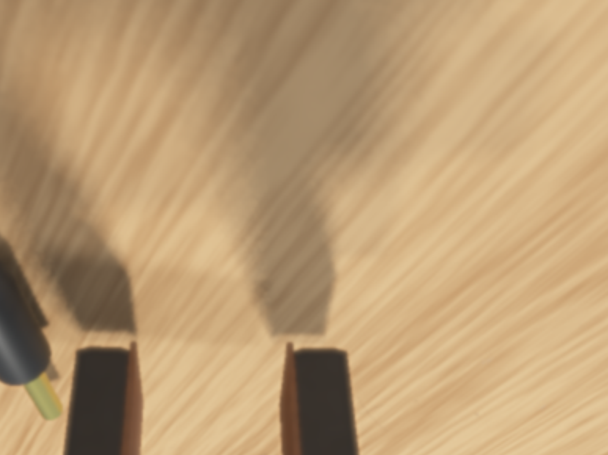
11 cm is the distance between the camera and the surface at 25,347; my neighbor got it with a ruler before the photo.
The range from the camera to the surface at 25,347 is 11 cm.
